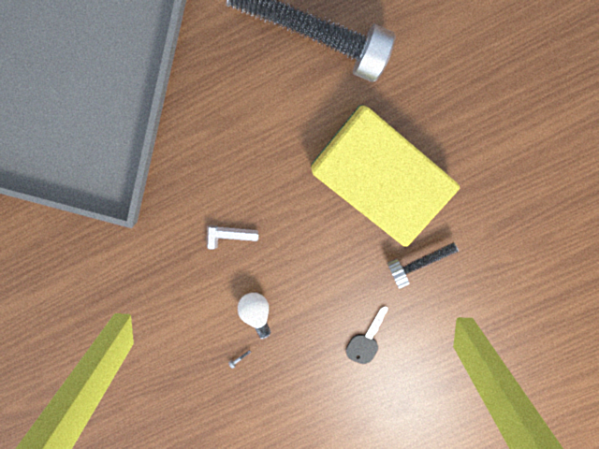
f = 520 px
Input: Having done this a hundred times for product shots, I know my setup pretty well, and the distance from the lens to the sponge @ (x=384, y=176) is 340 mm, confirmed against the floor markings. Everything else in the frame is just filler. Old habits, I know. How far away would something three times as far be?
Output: 1020 mm
